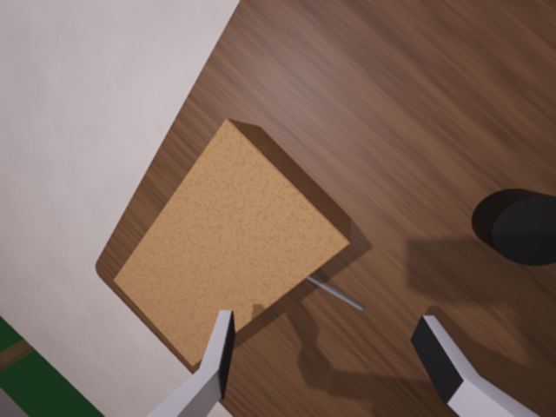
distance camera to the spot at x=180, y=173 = 19.3 centimetres
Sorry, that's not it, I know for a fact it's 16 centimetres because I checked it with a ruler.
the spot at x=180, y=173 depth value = 16 centimetres
